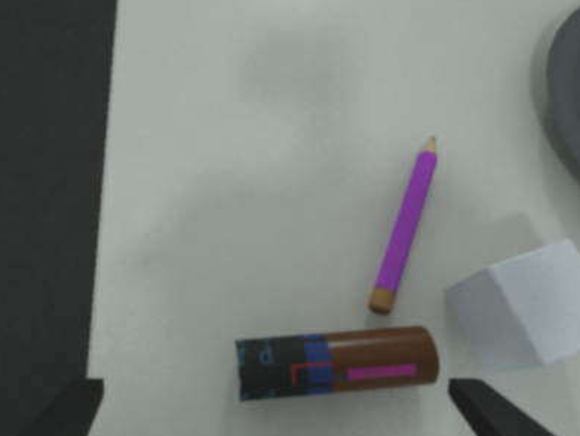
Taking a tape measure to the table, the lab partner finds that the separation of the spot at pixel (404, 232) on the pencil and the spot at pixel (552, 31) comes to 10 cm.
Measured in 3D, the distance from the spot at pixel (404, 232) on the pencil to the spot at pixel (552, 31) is 10 cm.
